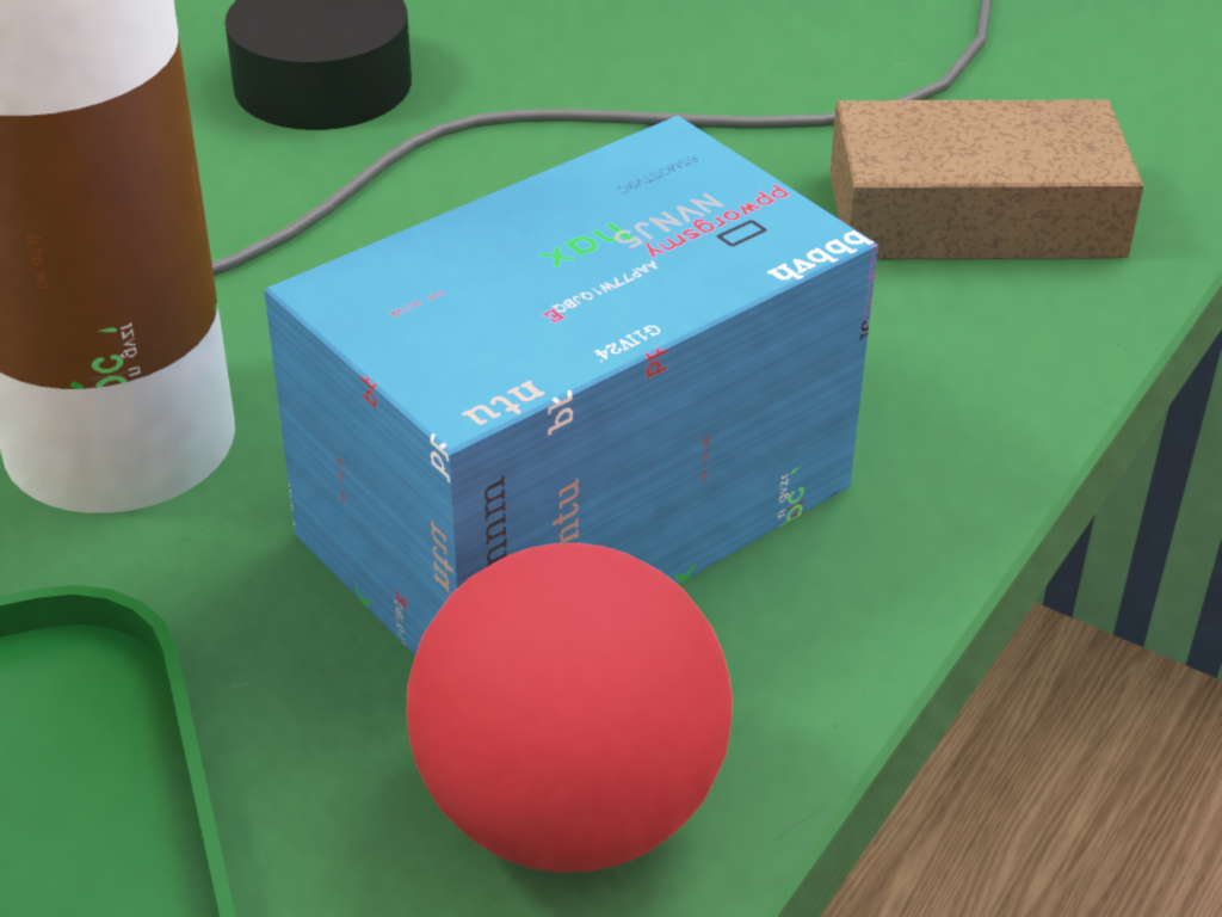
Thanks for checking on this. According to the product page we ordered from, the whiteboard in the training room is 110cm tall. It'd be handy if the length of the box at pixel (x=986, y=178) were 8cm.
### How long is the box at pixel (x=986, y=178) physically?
9cm

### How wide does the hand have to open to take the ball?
6.5cm

